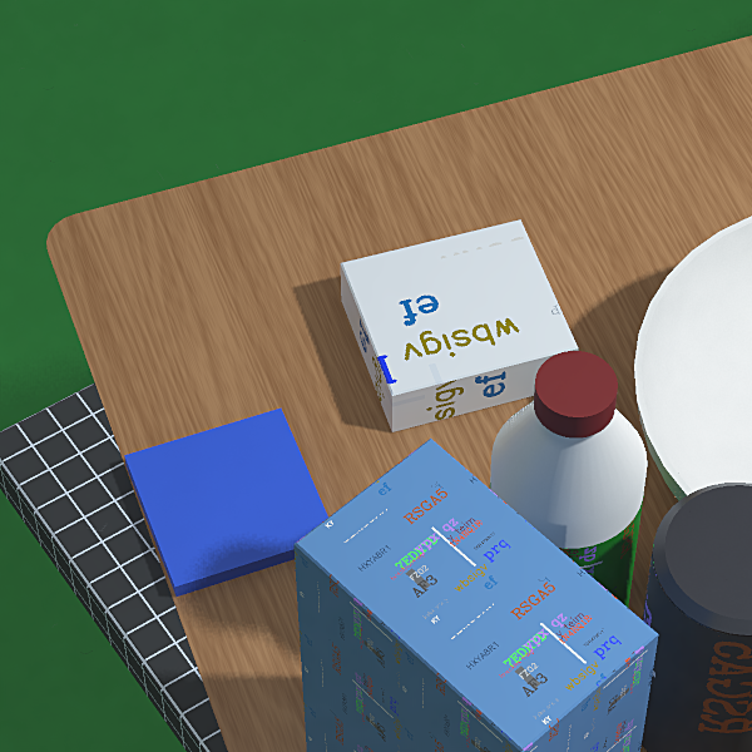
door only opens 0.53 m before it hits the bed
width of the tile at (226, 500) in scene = 0.071 m
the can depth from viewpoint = 0.906 m
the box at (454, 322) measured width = 0.088 m
